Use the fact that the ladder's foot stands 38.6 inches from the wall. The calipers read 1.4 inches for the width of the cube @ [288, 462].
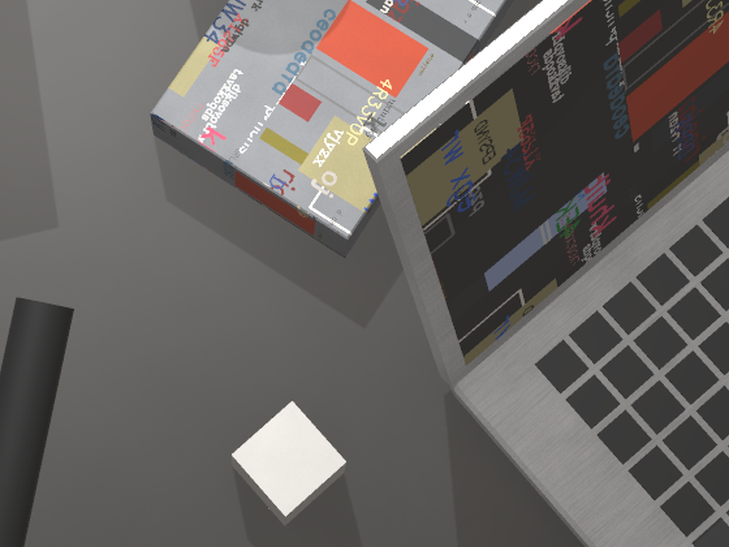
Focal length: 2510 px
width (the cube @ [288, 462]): 1.4 inches
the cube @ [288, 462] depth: 41.2 inches
